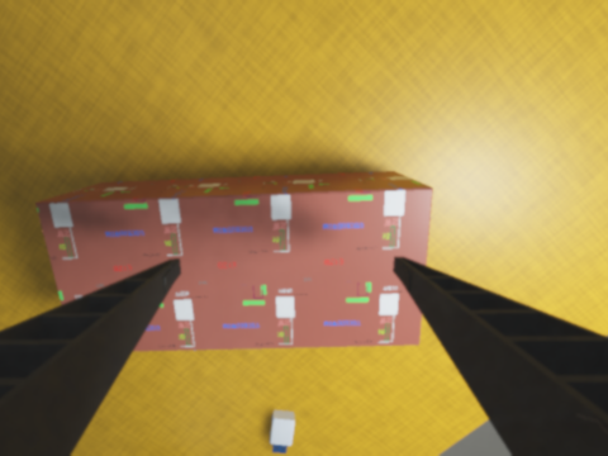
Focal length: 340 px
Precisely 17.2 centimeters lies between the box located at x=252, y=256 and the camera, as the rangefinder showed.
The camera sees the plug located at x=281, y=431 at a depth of 27.6 centimeters.
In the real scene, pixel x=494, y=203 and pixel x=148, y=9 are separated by 25 centimeters, point to point.
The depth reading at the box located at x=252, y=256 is 17.2 centimeters.
